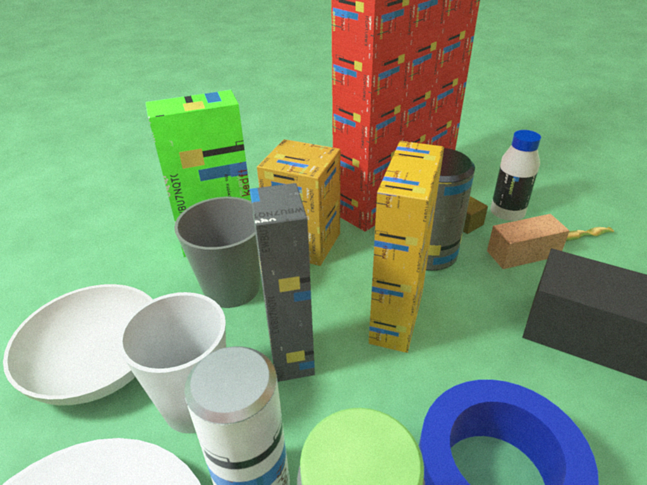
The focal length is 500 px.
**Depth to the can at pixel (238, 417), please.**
27 centimetres

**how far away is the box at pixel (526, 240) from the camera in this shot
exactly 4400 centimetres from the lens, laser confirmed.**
It looks closer to 53.5 centimetres, so I'd double-check that 4400 centimetres.

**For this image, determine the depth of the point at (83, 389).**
43.6 centimetres

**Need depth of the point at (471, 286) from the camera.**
53.4 centimetres

